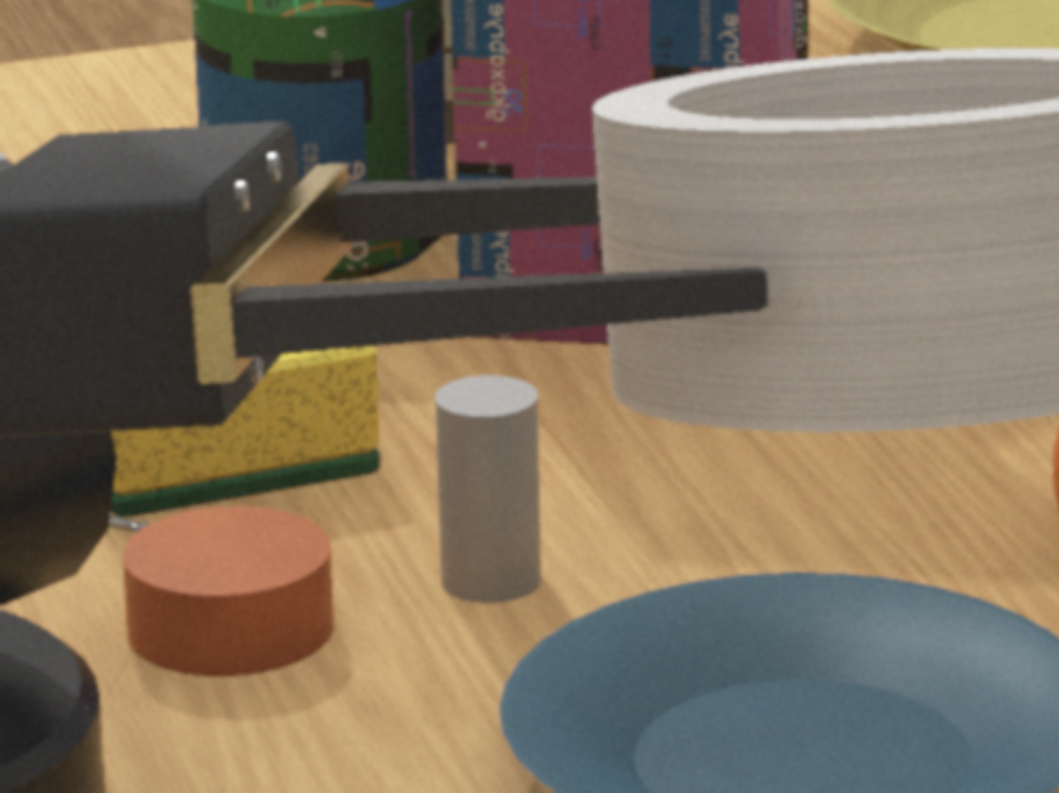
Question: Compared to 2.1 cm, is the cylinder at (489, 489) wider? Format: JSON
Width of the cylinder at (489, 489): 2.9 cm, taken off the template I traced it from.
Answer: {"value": true}

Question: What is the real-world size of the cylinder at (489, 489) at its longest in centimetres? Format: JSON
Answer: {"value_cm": 6.5}

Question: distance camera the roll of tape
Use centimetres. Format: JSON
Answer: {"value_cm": 85.8}

